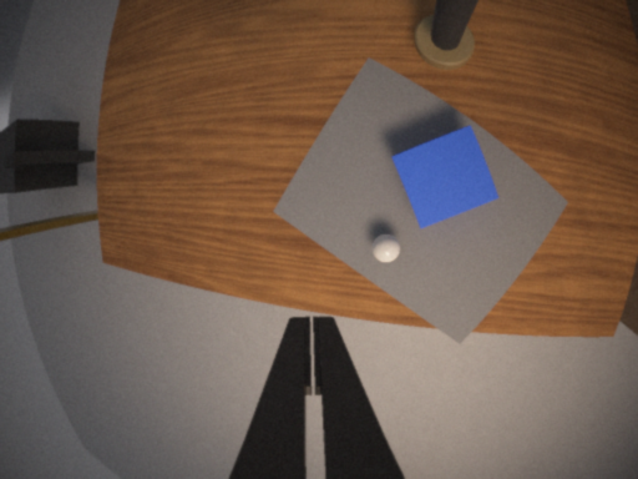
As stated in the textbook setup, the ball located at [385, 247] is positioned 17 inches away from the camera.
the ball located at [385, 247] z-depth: 17 inches
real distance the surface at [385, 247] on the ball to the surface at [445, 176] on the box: 5.3 inches
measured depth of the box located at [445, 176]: 14.9 inches
